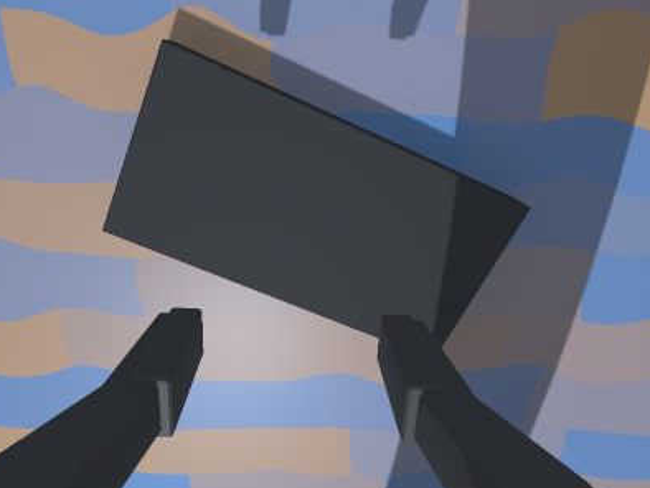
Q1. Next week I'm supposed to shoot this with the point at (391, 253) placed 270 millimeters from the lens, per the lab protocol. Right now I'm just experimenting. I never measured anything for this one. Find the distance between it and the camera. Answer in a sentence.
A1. The distance from the camera to the point at (391, 253) is 205 millimeters.

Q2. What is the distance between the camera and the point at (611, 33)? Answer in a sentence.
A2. Relative to the camera, the point at (611, 33) sits at a depth of 197 millimeters.

